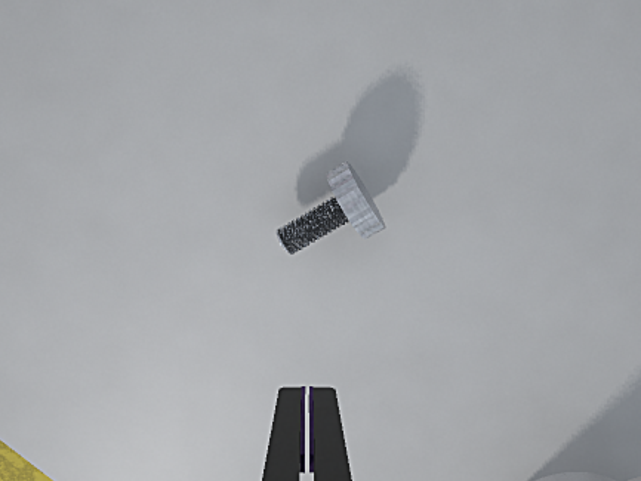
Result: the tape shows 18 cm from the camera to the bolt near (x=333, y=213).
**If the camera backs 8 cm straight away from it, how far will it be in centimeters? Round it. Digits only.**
26

